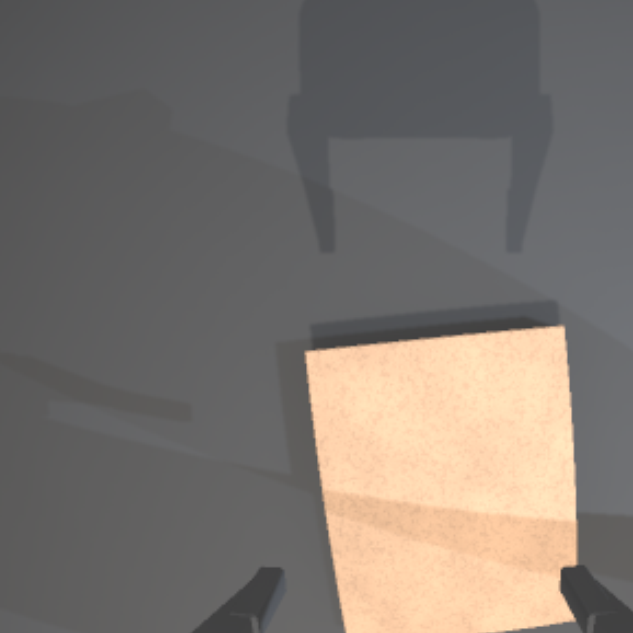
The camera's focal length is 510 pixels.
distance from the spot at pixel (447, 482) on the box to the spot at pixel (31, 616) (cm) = 36.8
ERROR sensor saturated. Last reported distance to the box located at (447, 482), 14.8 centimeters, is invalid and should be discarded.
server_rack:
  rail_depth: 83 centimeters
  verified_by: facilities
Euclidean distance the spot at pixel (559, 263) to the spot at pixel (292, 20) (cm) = 24
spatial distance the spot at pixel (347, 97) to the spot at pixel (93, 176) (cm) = 18.5
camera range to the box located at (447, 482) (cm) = 25.9
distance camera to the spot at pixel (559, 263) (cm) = 27.2
